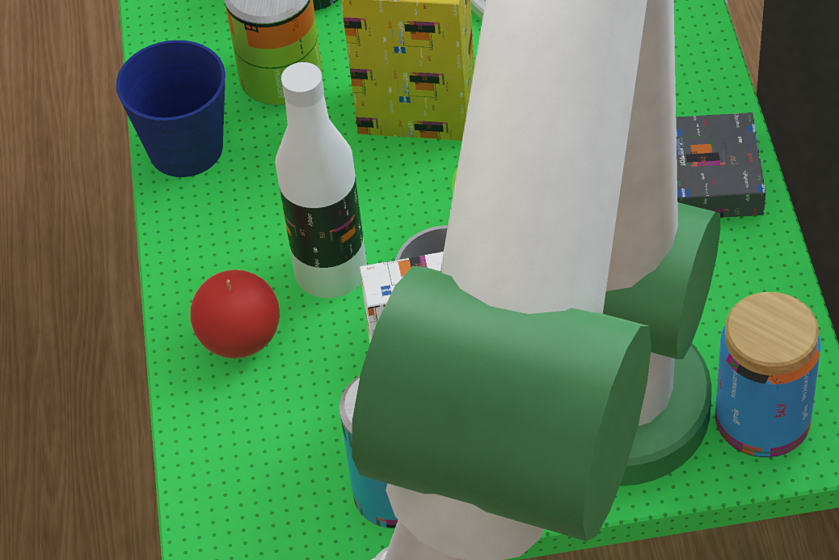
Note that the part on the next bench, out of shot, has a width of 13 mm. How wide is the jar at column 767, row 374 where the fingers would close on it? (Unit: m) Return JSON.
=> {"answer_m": 0.07}
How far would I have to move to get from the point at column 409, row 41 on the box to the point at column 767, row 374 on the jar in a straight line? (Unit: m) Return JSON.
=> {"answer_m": 0.43}
